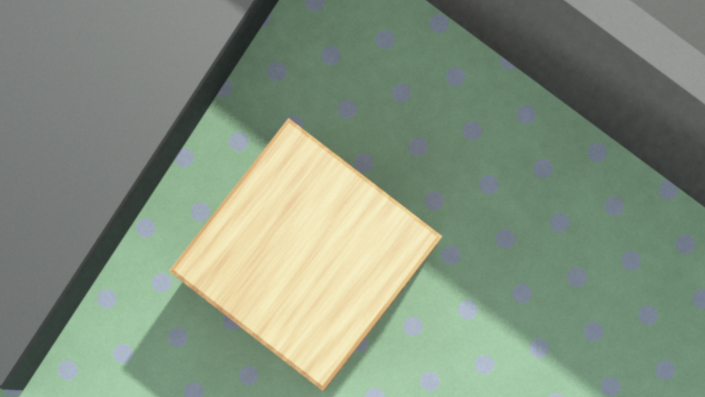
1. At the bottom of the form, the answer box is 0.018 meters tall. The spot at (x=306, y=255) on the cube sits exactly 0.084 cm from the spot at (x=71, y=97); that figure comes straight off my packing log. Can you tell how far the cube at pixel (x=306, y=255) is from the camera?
~0.608 meters.
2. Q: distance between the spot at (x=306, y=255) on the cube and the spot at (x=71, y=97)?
0.084 cm can't be right. It looks like about 0.084 meters.
